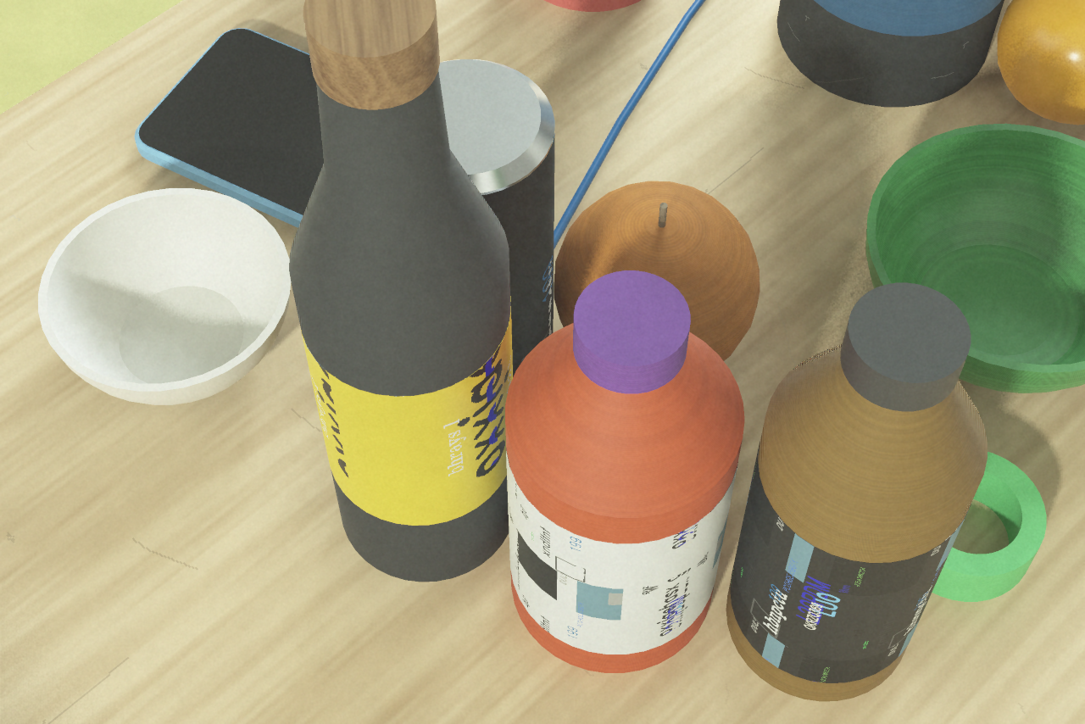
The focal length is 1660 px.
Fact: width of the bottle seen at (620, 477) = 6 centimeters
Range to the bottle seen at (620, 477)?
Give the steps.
Actual span = 6.0 cm (given)
Edges: (507, 471), (736, 471)
Span in the image = 736 − 507 = 229 px
Depth = focal length × actual span / span in the image = 1660 × 6.0 / 229 = 43.5 cm
